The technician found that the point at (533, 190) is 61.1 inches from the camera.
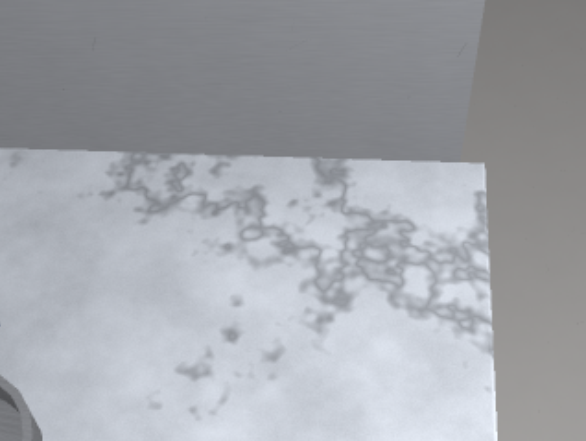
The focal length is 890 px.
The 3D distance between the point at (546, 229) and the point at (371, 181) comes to 39.3 inches.
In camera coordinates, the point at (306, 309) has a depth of 19.6 inches.
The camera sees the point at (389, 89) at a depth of 31.6 inches.
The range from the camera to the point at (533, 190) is 61.1 inches.
